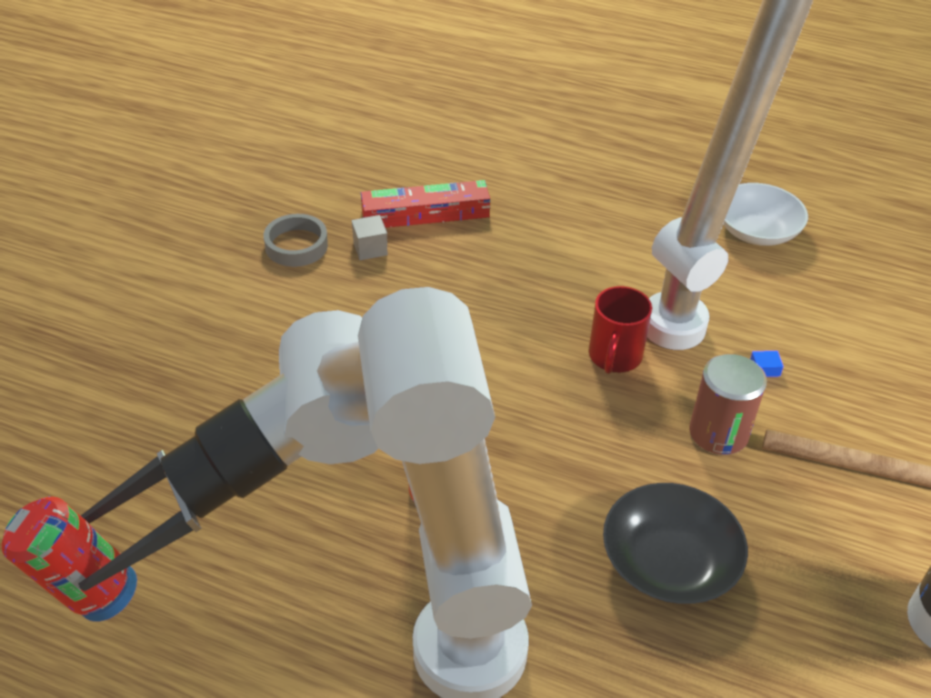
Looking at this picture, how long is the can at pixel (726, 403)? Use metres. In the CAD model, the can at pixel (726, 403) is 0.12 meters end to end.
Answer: 0.12 meters.
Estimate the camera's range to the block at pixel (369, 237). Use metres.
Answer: ~1.48 meters.
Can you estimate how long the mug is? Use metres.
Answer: ~0.11 meters.
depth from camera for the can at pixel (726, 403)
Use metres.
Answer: ~1.21 meters.
